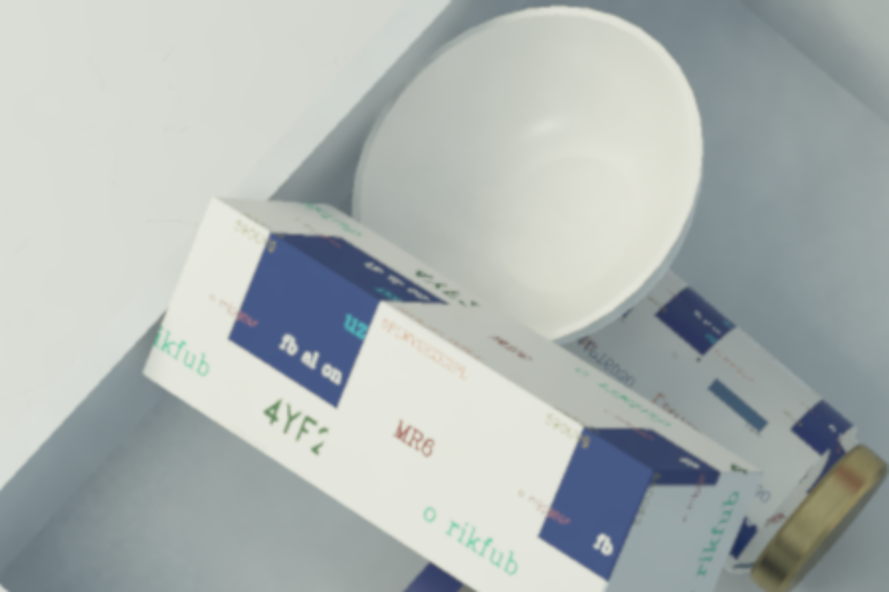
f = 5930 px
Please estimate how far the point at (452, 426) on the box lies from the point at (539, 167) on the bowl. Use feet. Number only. 0.6
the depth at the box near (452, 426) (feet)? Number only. 6.6
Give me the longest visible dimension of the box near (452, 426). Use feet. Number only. 0.7
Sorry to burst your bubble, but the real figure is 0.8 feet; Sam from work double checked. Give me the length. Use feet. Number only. 0.8
